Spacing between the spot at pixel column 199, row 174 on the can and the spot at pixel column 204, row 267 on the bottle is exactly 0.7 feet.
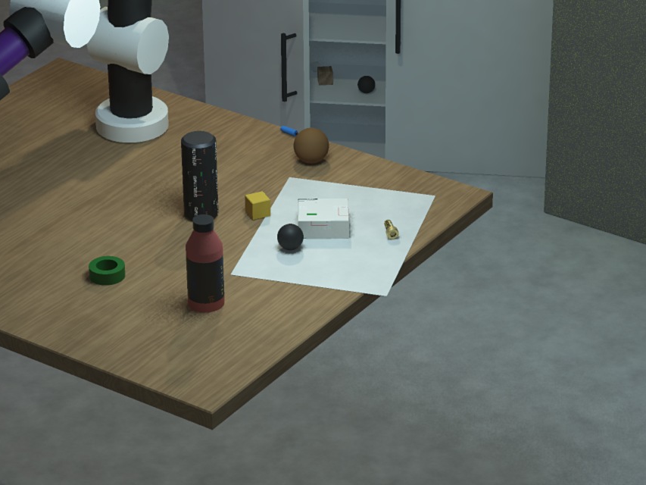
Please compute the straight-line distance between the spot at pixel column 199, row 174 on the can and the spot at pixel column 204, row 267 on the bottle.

Based on your figure, 0.7 feet.

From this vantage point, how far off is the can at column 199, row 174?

9.7 feet from the camera.

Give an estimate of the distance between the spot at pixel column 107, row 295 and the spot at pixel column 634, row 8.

Straight line: 4.7 feet.

